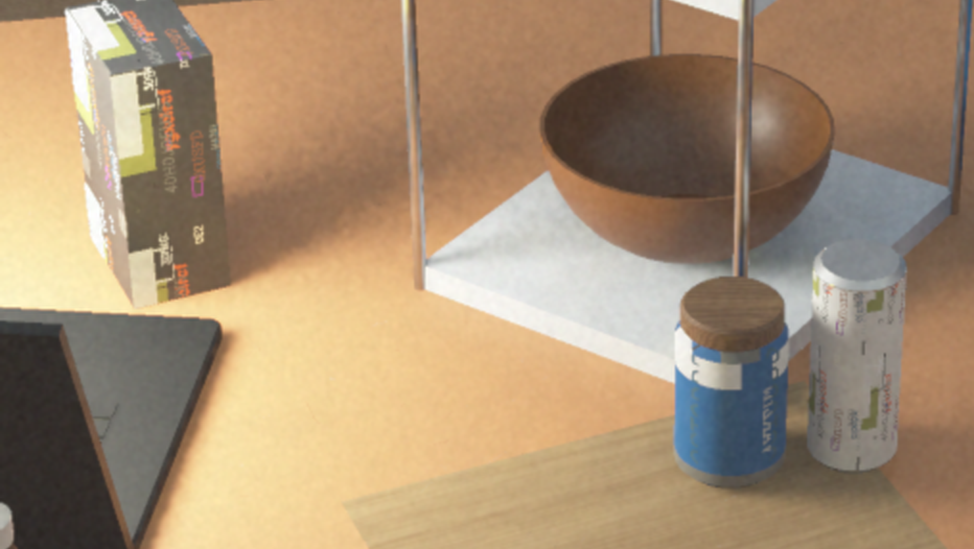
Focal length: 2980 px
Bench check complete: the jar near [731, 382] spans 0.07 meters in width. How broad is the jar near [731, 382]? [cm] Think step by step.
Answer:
Actual size = 7.0 cm, as given
So the width is 7.0 cm.
